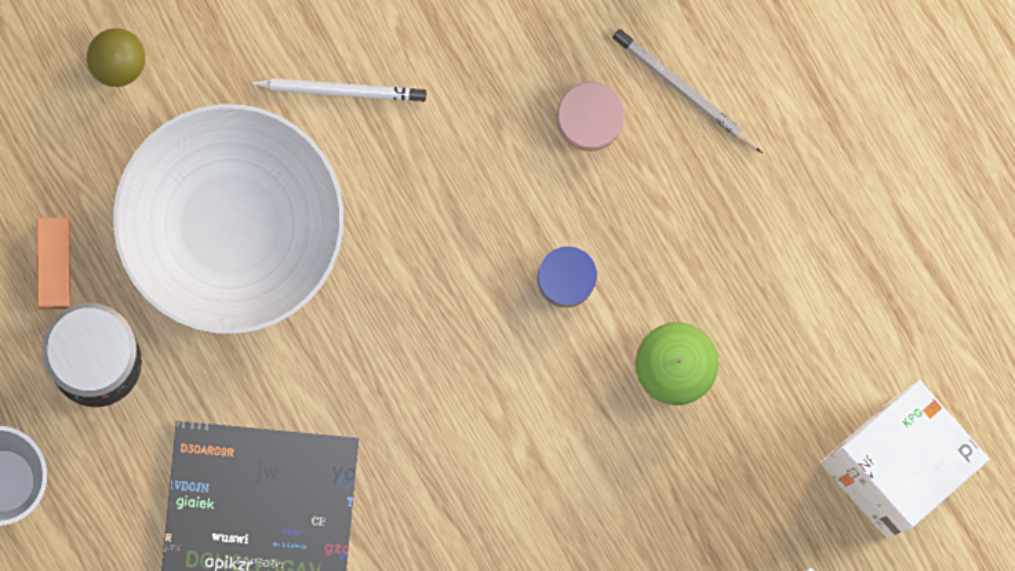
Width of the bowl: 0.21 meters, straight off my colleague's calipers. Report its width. 0.21 meters
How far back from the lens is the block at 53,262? 5.12 meters from the camera.
